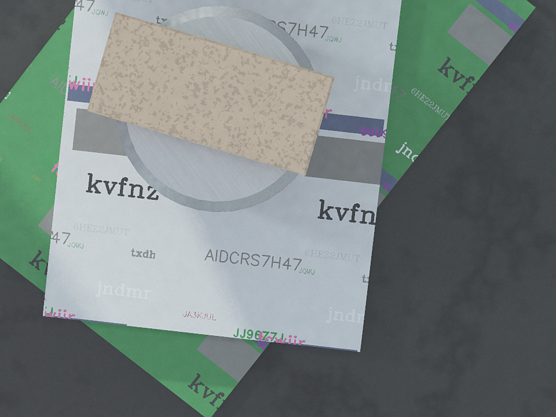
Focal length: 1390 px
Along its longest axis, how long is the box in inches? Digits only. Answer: 3
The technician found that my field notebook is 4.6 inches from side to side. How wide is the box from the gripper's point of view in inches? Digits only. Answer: 1.3
